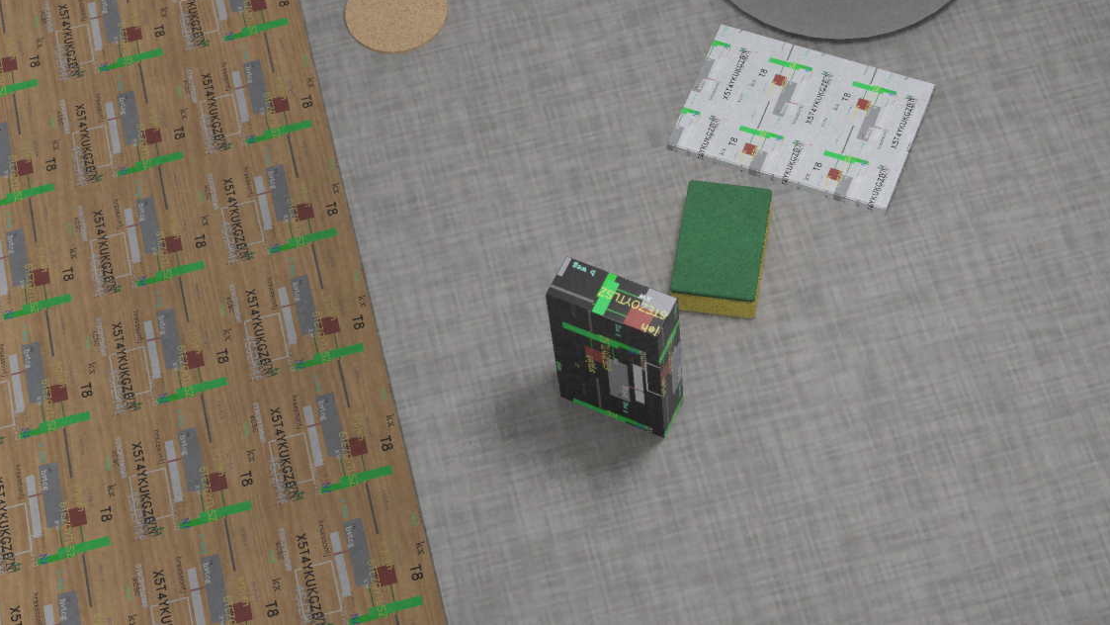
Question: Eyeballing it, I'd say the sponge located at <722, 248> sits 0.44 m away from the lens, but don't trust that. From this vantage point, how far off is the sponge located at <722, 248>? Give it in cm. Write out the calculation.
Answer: Actual size: about 7.2 cm
Endpoints: (678, 241), (764, 255)
Size in pixels = sqrt((764 - 678)^2 + (255 - 241)^2) = 87 px
Focal length: about 2340 px
Distance from the camera = focal length * actual size / size in pixels = 2340 * 7.2 / 87 = 193.7 cm
